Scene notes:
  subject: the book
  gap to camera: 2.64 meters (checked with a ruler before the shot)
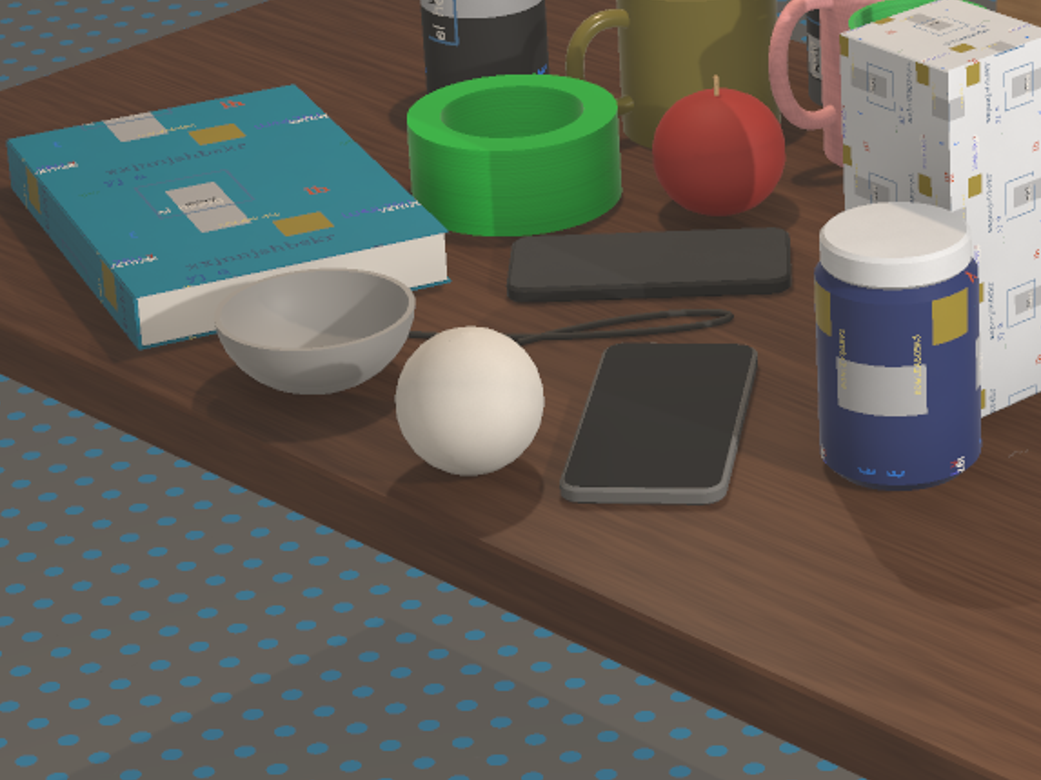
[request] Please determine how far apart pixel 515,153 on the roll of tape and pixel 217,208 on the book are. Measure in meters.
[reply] Approximately 0.21 meters
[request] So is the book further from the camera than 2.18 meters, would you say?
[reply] Yes
